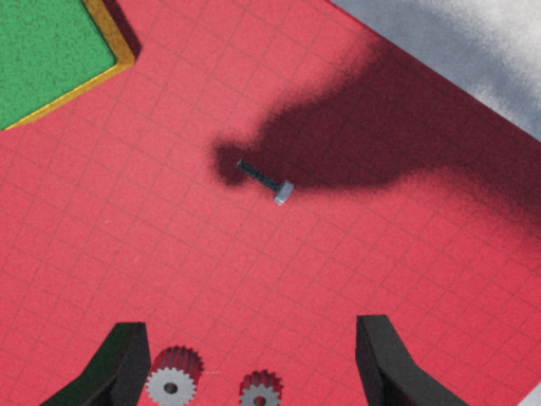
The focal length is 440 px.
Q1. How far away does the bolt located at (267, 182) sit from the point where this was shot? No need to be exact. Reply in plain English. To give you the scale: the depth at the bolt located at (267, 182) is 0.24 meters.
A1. That's 0.24 meters.

